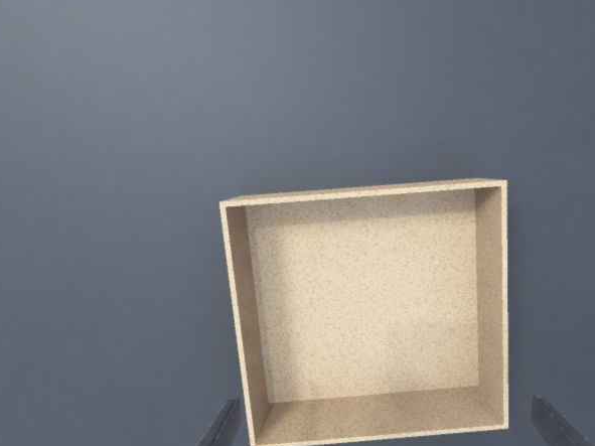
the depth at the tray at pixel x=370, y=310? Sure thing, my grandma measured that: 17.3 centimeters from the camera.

17.3 centimeters.

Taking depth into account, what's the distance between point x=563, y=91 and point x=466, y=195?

6.8 centimeters.

